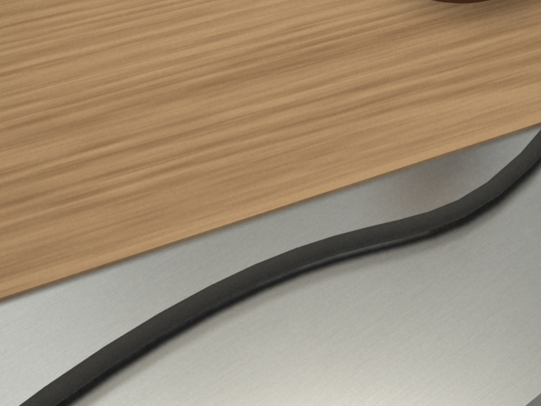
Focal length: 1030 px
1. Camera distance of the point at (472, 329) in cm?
29.8
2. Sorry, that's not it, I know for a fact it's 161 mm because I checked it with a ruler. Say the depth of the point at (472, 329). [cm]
16.1
